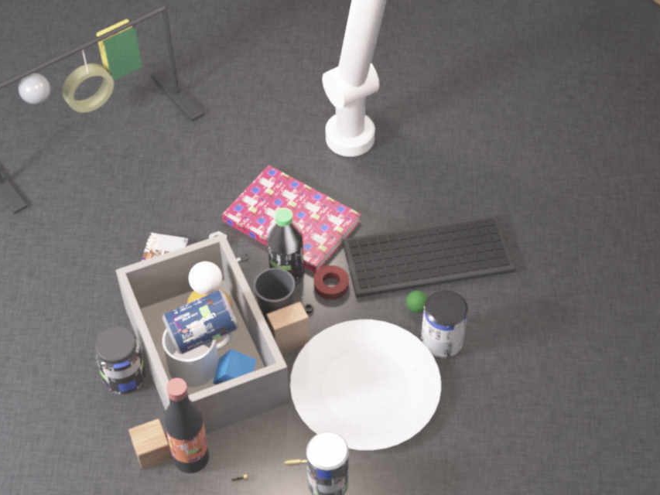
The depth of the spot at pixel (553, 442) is 2.03 m.
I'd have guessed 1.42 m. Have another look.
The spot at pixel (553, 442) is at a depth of 2.03 m.
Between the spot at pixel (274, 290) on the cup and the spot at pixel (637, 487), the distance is 0.7 m.
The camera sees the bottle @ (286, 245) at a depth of 2.12 m.
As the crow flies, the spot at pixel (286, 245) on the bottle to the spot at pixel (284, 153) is 0.35 m.
